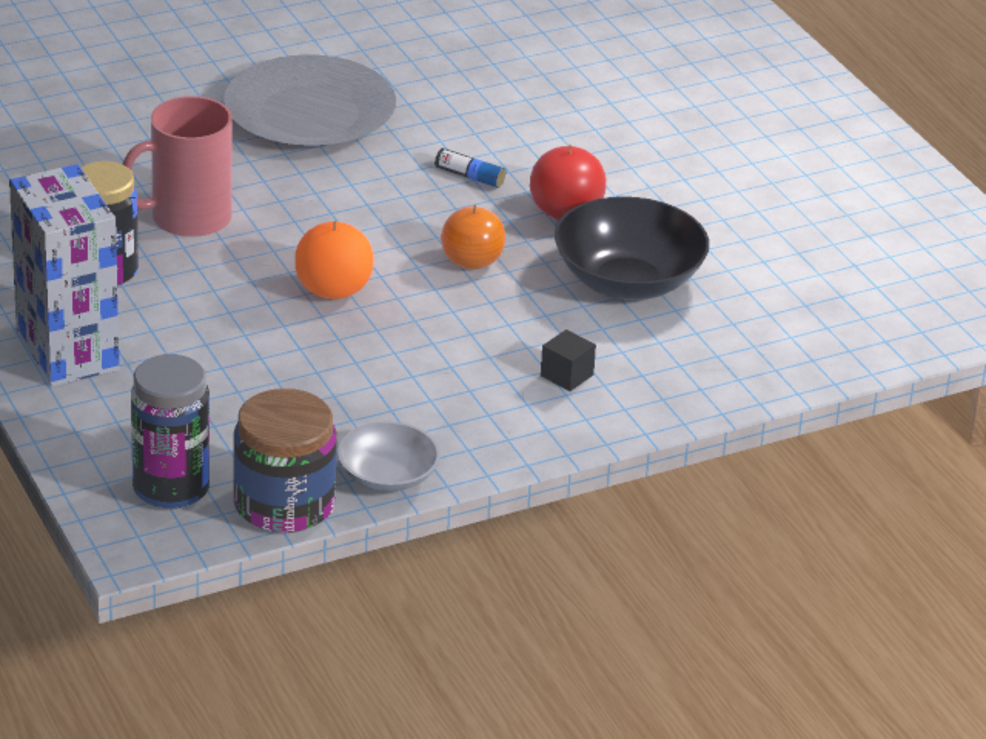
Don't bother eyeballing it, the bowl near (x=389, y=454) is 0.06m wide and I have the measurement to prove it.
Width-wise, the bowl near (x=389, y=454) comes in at 0.06m.
